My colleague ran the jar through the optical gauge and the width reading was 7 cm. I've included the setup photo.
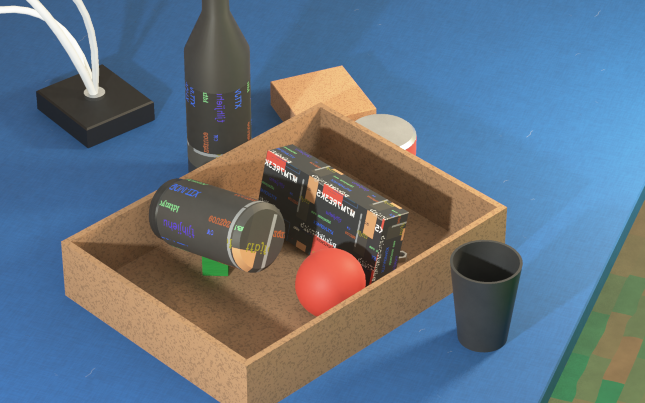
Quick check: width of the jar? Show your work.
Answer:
True span ≈ 7.0 cm (given)
There's nothing to calculate: the width is 7.0 cm.
